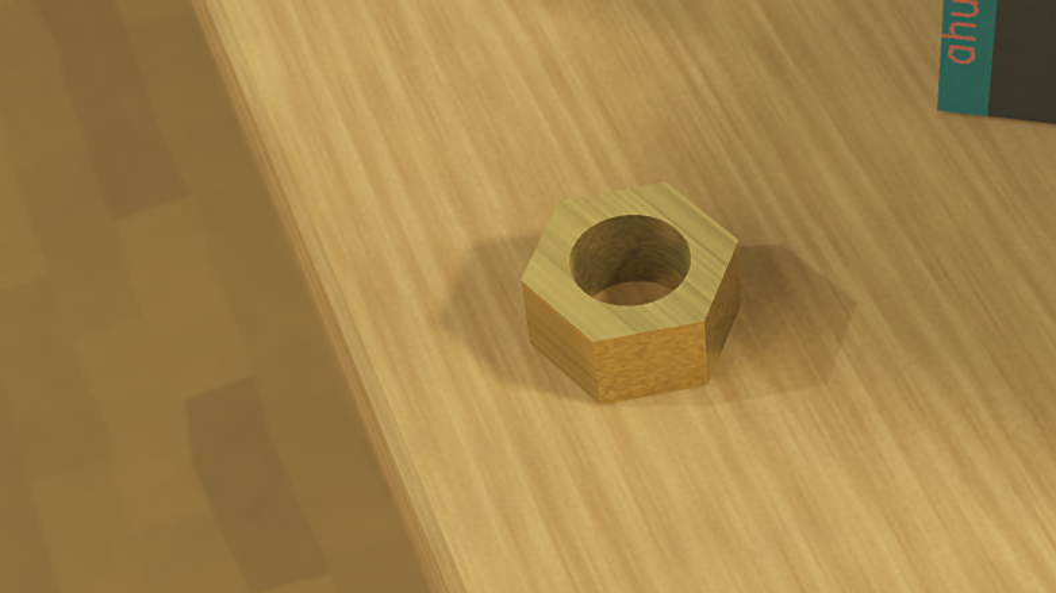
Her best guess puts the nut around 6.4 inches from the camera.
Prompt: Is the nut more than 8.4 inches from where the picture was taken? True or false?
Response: True.

